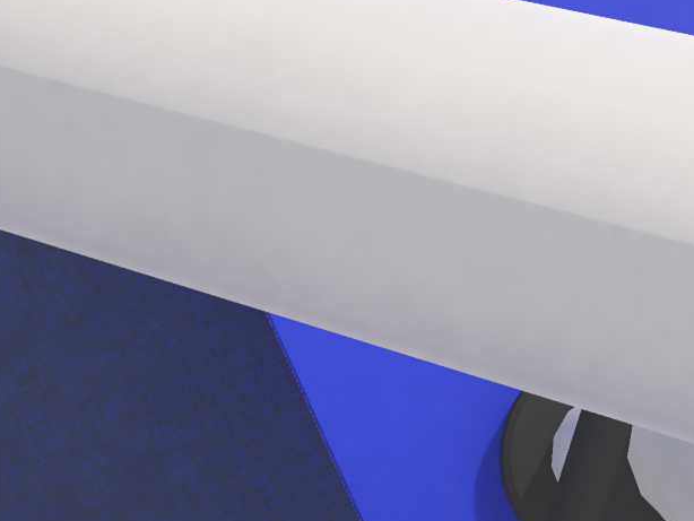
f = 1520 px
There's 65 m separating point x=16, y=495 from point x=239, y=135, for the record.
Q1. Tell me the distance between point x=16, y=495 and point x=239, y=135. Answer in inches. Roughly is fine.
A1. Roughly 65 inches. The 65 m figure must have the wrong number or unit.

